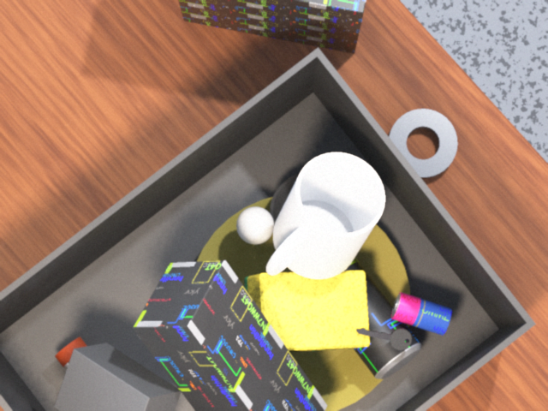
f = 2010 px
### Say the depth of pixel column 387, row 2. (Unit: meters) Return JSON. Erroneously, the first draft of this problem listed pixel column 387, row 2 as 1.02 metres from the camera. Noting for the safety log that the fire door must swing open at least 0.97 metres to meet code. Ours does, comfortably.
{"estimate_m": 1.95}

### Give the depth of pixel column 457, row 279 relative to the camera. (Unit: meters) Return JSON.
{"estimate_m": 1.92}

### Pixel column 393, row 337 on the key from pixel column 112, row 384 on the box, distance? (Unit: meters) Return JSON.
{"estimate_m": 0.27}

